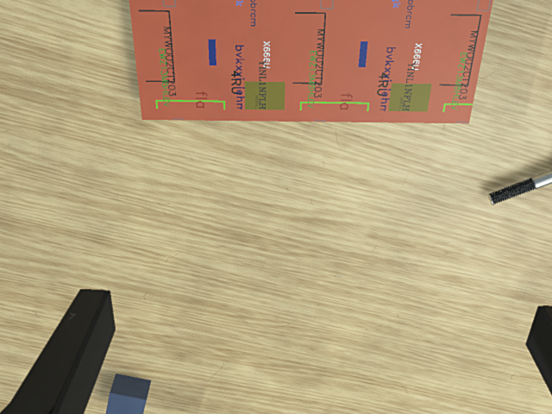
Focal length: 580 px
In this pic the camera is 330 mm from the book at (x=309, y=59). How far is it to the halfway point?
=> 165 mm.
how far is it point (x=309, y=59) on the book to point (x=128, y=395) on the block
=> ~303 mm.
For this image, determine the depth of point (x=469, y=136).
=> ~373 mm.
